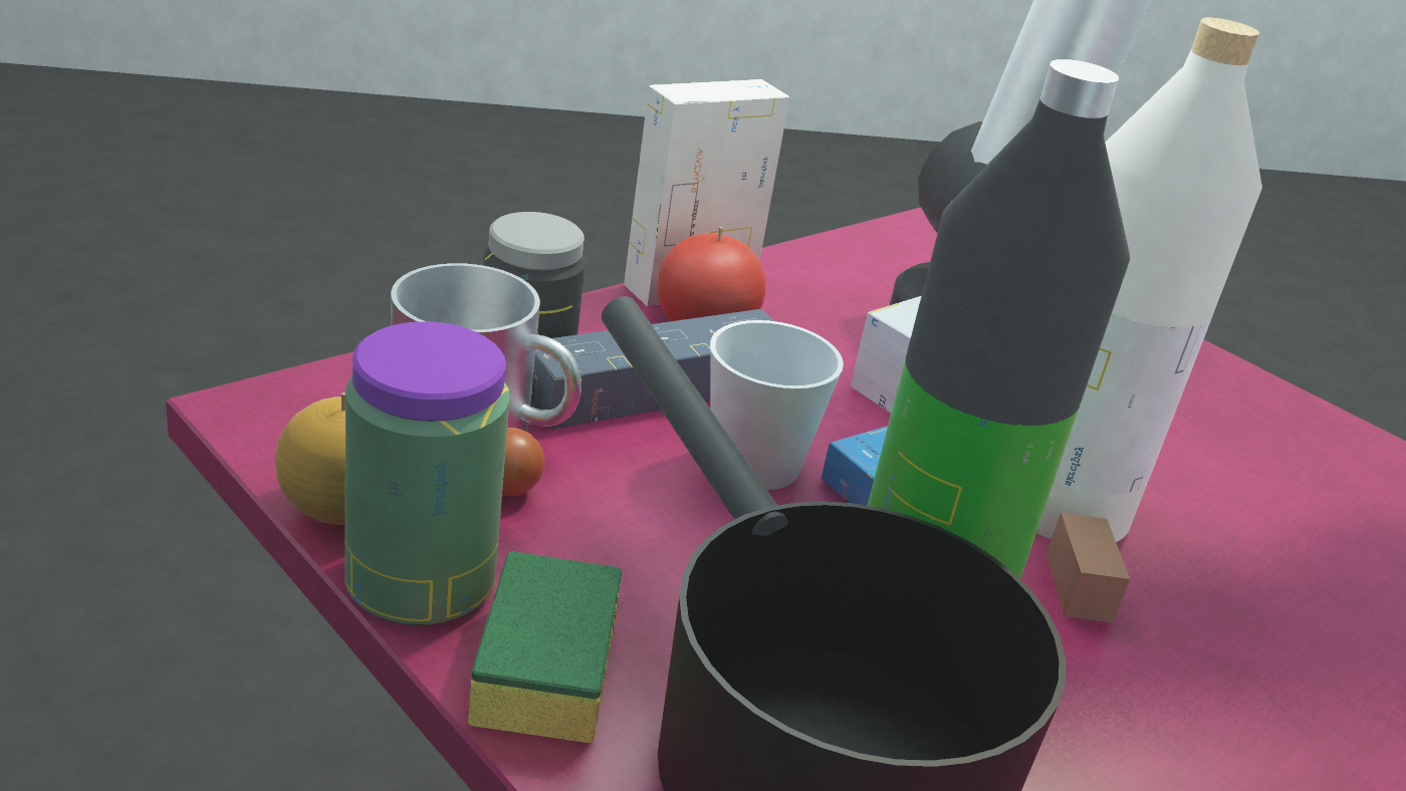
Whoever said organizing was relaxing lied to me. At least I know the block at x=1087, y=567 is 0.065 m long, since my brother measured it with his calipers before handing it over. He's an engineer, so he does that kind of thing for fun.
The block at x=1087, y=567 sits 0.737 m from the camera.
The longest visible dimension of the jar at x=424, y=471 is 0.151 m.
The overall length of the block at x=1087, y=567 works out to 0.065 m.
